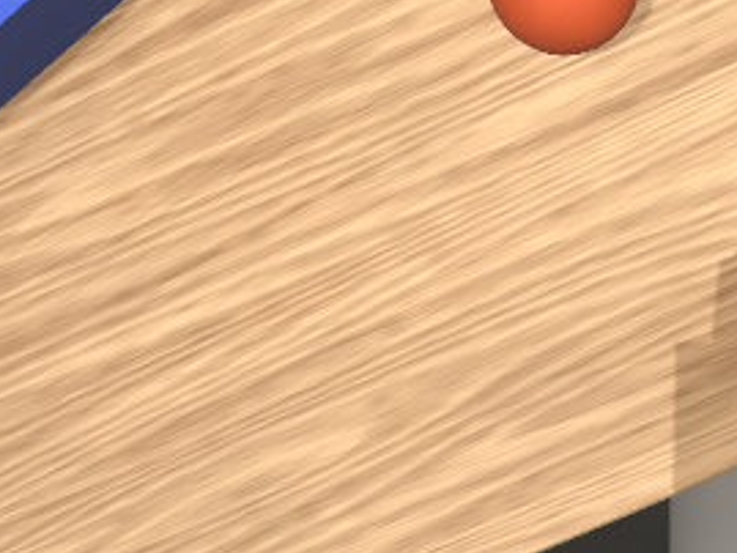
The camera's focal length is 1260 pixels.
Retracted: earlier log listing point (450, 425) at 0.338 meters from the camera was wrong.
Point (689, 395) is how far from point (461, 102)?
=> About 0.116 meters apart.
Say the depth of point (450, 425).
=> Its depth is about 0.41 meters.
